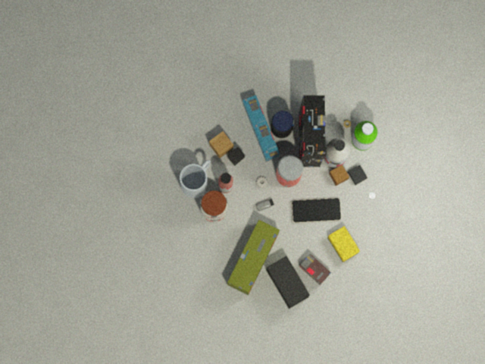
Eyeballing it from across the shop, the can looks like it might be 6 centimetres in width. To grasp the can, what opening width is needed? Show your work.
Depth ≈ 392.9 cm
Opposite edges: (278, 167), (301, 174)
Size in pixels = √((301 − 278)² + (174 − 167)²) = 24 px
Focal length ≈ 1380 px
Physical size = depth × size in pixels / focal length = 392.9 × 24 / 1380 = 6.8 cm
